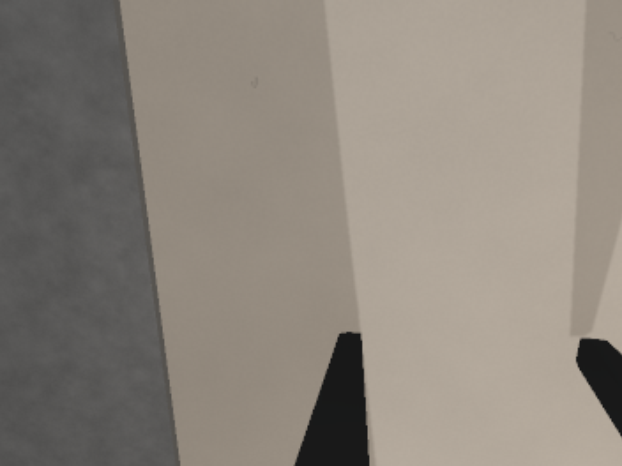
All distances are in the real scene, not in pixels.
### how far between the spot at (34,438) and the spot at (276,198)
Roughly 145.2 cm.

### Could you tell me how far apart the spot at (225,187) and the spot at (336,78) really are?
Roughly 3.4 cm.

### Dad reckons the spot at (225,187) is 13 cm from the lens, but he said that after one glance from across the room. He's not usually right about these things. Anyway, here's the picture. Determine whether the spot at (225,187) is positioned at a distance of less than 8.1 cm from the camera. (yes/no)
No.

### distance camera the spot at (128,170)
Roughly 105.2 cm.

